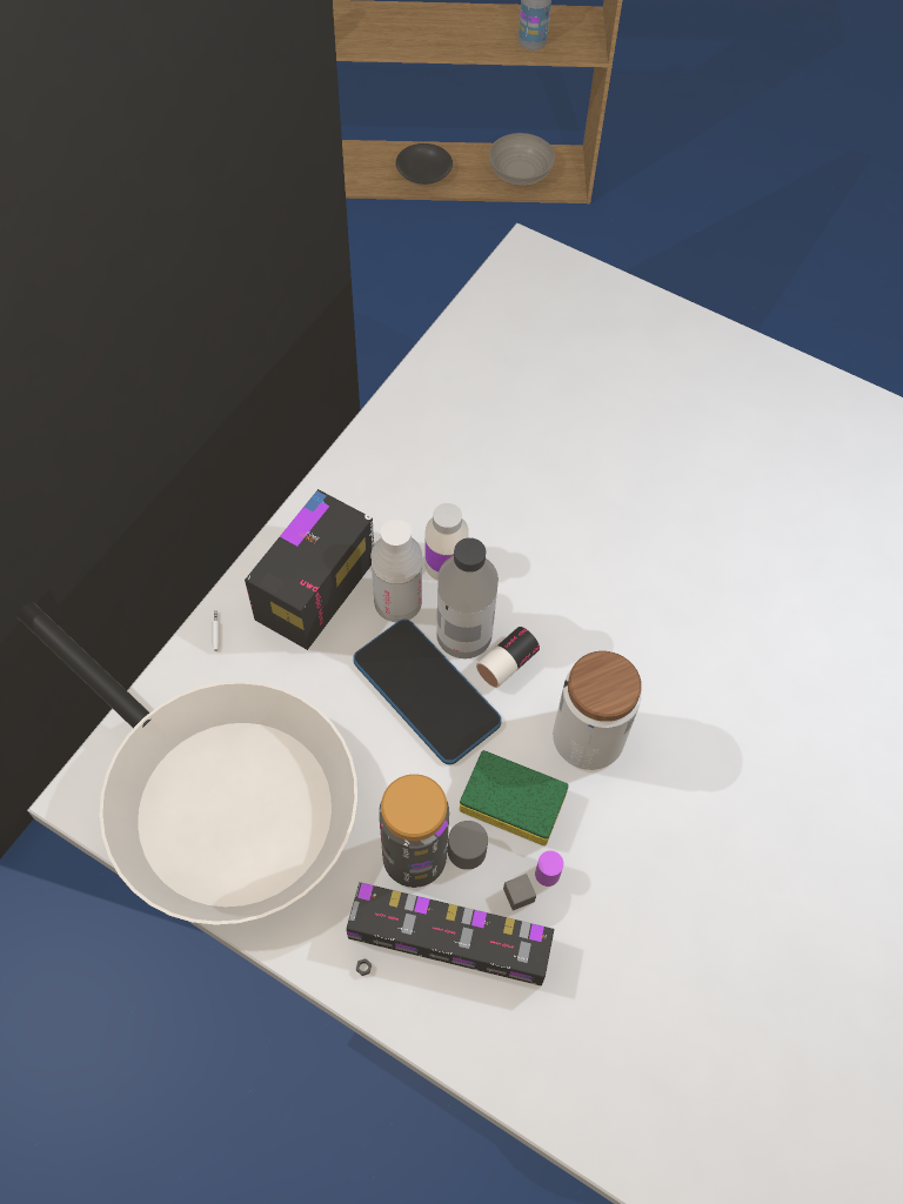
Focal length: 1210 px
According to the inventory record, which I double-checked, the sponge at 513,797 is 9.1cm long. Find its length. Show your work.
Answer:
Actual span ≈ 9.1 cm (your figure)
Answer: 9.1 cm
